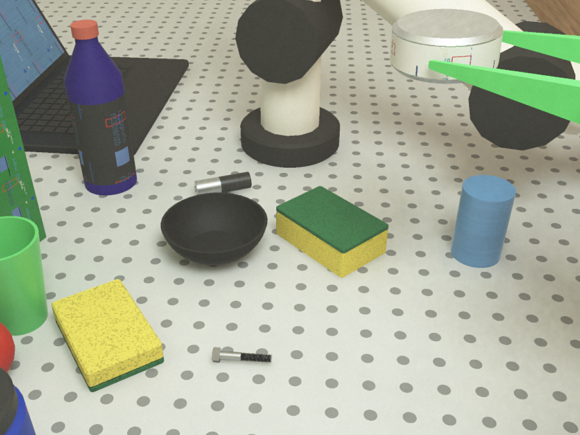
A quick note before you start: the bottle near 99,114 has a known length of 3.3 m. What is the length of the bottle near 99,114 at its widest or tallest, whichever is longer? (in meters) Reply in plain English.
I think there's been a mix-up: it looks like 0.214 m, not 3.3 m.
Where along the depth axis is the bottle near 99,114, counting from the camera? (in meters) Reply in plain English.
The depth is 0.782 m.
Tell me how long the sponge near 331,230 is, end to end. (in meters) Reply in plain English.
About 0.12 m.
